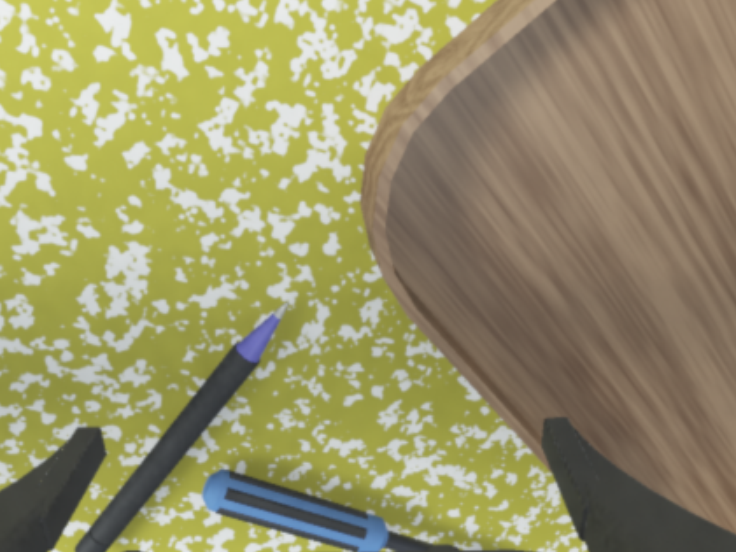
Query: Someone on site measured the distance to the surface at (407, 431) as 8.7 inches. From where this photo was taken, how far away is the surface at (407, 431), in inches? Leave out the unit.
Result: 8.7
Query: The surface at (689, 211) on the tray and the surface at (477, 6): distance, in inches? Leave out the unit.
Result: 3.5
